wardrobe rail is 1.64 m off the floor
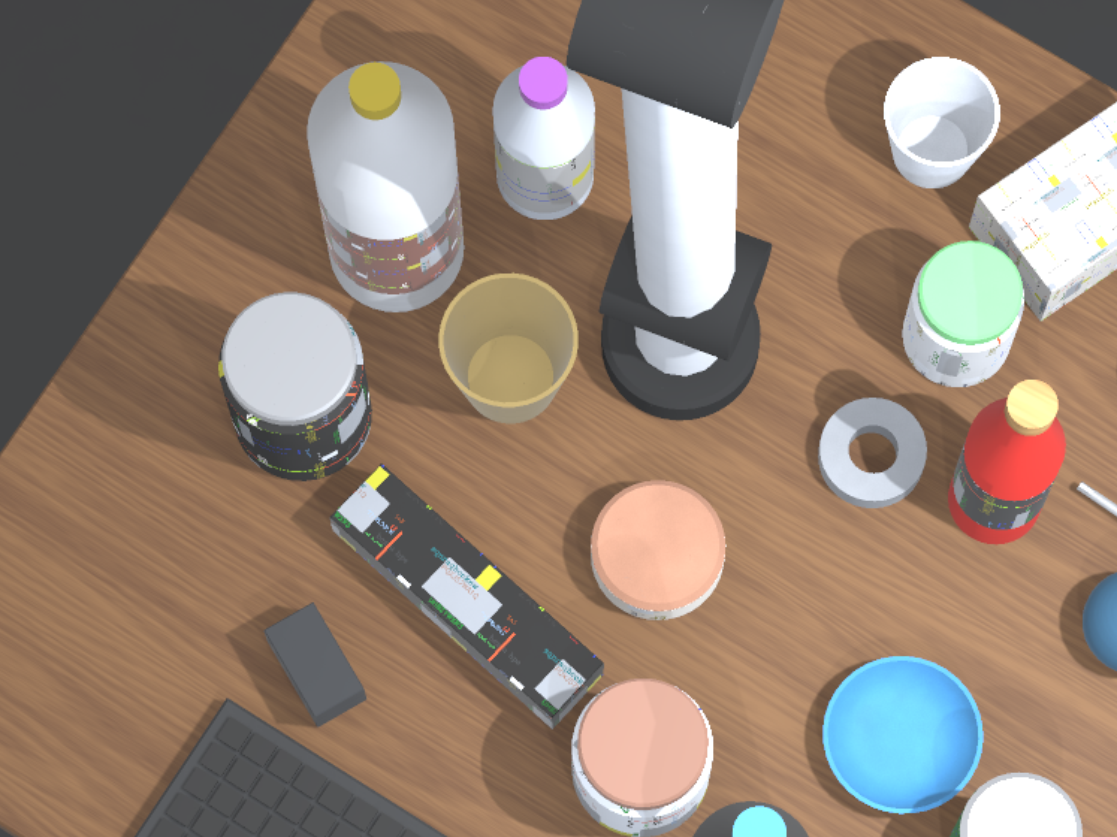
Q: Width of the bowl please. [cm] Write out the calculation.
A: Depth ≈ 264.6 cm
Edges: (823, 734), (981, 734)
Size in the image = 981 - 823 = 158 px
Focal length ≈ 4210 px
Real size = depth * size in the image / focal length = 264.6 * 158 / 4210 = 9.9 cm
